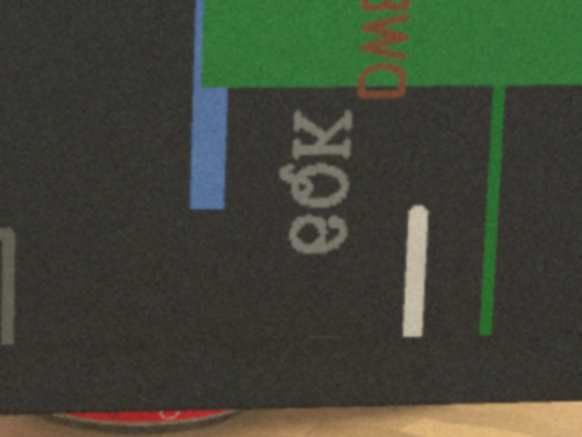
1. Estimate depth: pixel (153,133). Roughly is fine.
approximately 52cm
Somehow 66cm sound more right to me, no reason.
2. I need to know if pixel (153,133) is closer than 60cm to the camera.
yes
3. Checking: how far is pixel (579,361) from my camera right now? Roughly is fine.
approximately 54cm
